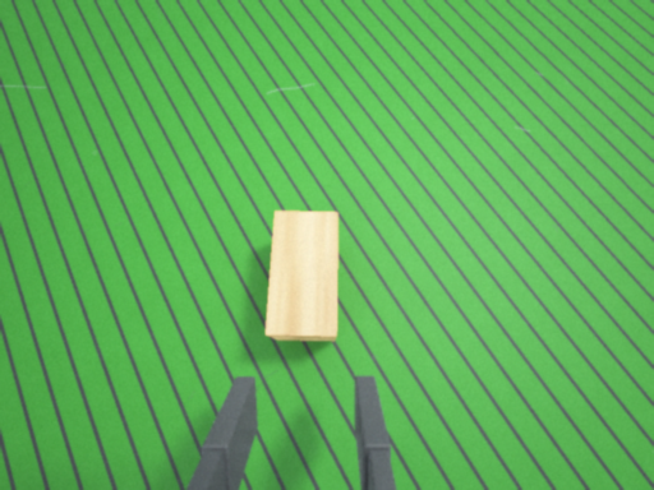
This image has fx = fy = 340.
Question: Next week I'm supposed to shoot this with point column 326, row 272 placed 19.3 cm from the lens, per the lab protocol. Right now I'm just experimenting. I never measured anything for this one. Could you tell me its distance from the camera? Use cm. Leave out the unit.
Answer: 14.8

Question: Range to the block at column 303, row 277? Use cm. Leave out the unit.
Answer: 14.8

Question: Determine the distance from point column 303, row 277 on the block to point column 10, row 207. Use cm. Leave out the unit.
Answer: 18.3

